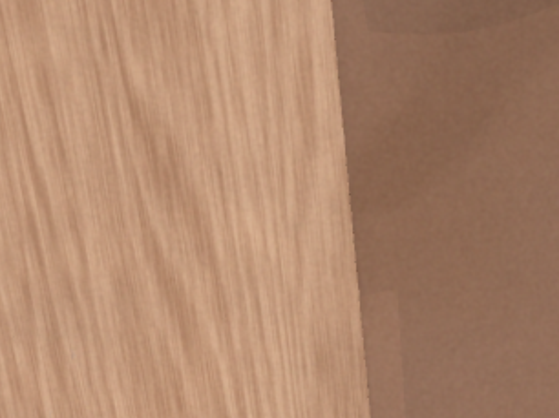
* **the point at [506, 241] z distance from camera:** 5 inches
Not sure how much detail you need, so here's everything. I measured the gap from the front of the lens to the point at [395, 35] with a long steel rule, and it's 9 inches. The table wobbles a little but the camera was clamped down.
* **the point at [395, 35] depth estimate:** 9 inches
